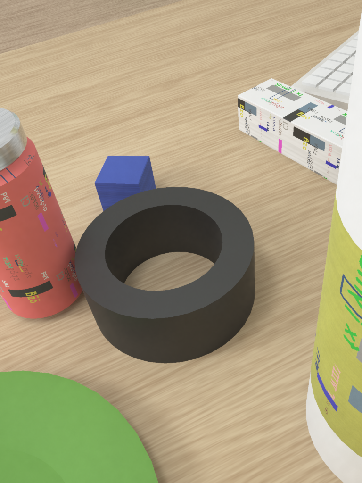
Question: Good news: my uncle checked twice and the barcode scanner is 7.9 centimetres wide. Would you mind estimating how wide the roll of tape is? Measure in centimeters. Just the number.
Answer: 10.9

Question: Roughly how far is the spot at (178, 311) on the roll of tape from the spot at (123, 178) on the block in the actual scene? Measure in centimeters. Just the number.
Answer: 14.9

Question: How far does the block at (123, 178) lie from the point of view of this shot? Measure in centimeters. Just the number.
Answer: 37.5

